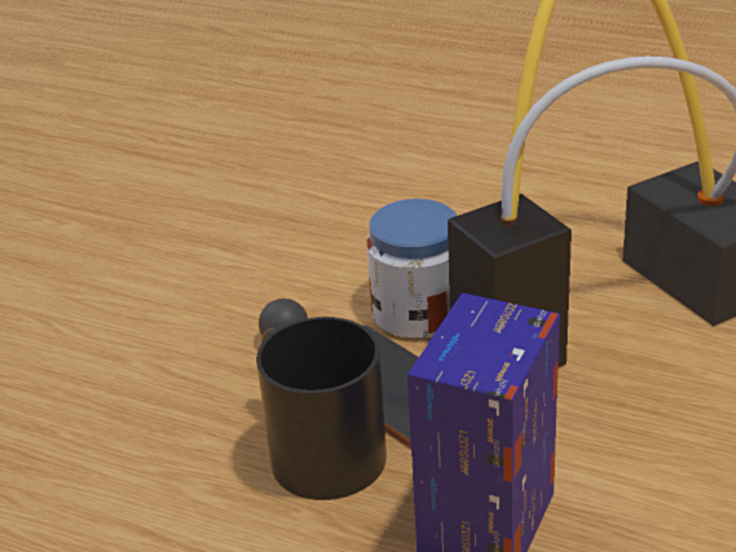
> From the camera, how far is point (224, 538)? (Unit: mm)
That's 846 mm.
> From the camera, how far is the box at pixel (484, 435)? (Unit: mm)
I'd say 727 mm.
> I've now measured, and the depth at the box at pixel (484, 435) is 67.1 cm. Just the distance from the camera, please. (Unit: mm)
671 mm, as you mentioned.
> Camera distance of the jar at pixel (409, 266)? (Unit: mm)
It's 899 mm away.
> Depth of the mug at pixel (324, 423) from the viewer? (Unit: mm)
Depth: 765 mm.
